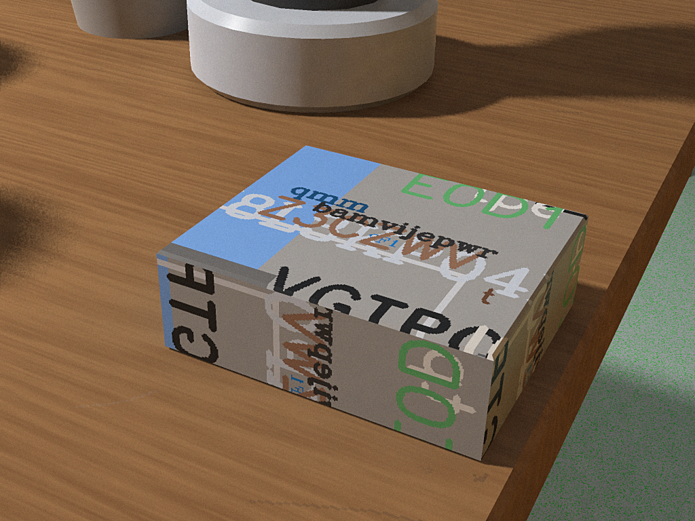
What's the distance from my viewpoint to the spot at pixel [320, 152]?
273 millimetres
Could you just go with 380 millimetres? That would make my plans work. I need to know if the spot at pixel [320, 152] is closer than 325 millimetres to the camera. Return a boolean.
true
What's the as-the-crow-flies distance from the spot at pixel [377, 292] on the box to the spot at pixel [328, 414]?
32 millimetres
